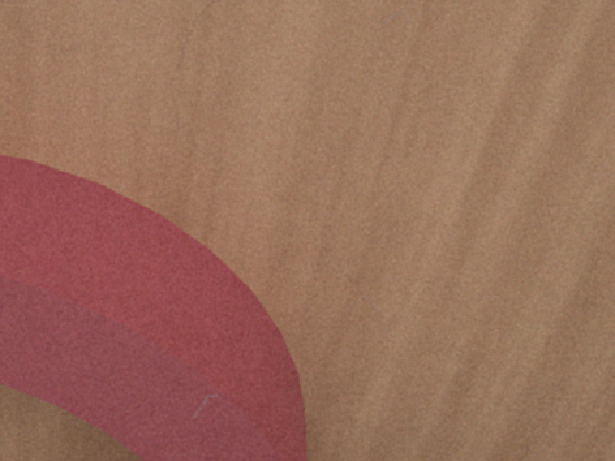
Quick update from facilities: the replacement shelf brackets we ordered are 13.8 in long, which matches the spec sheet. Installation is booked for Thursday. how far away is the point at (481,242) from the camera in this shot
3.8 in
